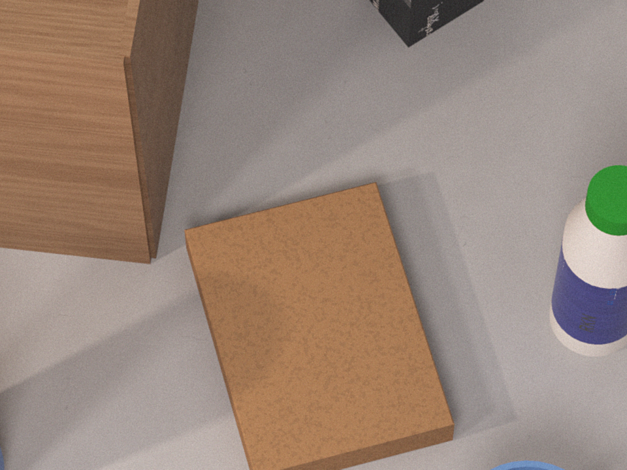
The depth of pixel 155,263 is 4.5 feet.
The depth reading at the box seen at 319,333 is 4.4 feet.
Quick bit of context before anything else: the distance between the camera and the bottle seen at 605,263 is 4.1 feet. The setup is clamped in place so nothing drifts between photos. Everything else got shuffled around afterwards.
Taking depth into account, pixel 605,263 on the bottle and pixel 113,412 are 0.8 feet apart.
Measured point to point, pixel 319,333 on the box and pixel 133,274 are 0.3 feet apart.
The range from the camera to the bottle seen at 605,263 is 4.1 feet.
